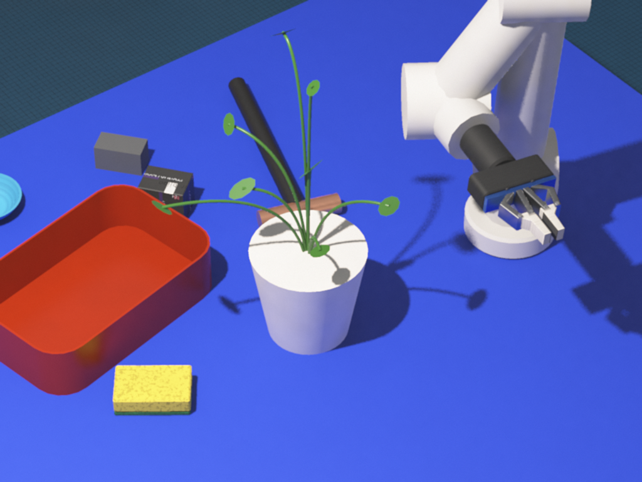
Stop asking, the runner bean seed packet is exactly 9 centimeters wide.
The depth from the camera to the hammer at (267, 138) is 290 centimeters.
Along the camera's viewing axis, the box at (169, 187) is 279 centimeters out.
